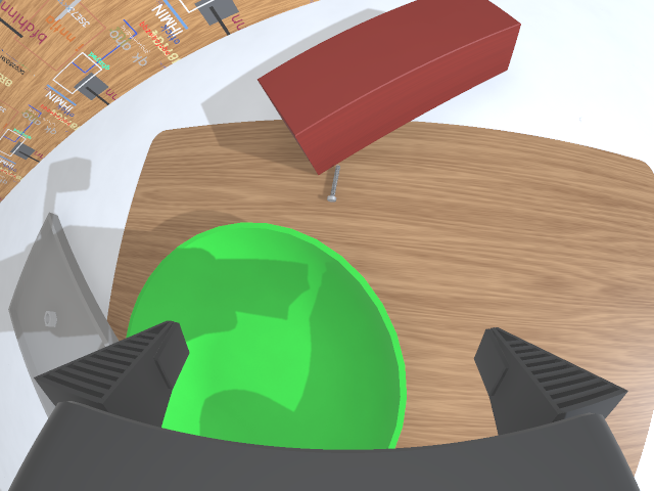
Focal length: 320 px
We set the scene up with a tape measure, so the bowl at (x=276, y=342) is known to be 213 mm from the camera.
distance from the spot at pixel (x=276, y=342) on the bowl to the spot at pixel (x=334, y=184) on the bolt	121 mm.
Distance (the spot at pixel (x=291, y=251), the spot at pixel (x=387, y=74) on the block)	130 mm.
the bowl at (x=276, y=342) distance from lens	213 mm.
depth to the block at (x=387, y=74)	181 mm.
